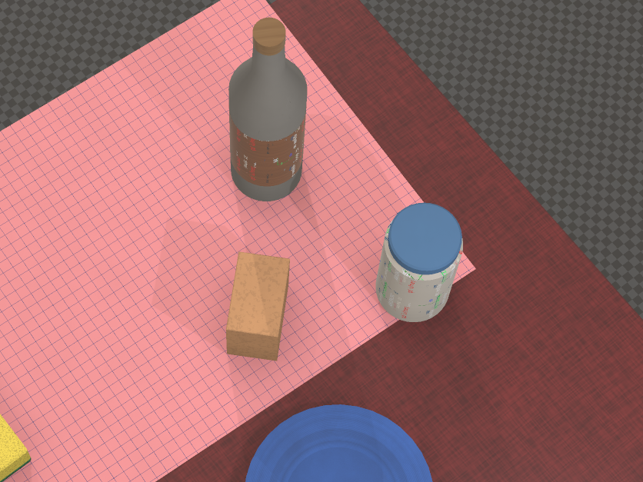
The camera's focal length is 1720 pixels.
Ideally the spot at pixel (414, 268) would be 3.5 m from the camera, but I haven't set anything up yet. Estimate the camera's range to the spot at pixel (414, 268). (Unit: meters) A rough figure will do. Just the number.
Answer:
1.6
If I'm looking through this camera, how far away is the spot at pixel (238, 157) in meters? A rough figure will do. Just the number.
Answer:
1.7
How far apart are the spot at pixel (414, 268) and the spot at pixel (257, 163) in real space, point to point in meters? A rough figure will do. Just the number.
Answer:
0.2
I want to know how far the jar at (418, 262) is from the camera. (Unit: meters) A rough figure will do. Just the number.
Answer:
1.6
